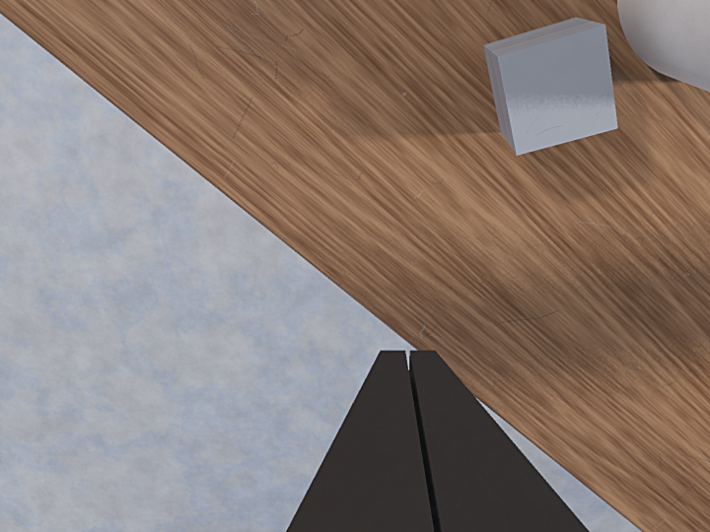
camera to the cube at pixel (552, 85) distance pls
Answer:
21 centimetres
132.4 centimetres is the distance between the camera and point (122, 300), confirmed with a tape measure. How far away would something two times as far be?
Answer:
264.8 centimetres
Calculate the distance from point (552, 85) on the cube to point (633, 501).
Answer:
24.7 centimetres
